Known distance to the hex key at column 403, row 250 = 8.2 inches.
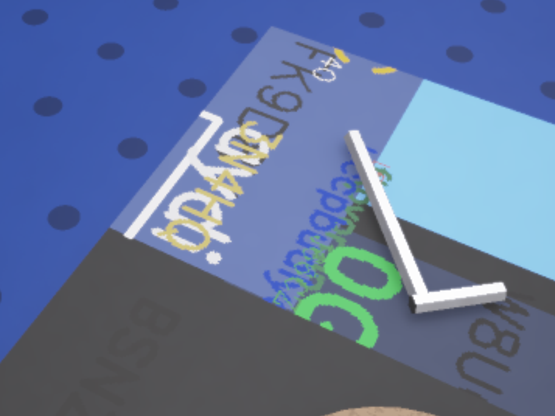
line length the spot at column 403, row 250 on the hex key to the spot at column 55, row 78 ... 5 inches.
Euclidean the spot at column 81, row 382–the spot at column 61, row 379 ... 0.2 inches.
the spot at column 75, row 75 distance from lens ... 9.9 inches.
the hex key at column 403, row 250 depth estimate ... 8.2 inches.
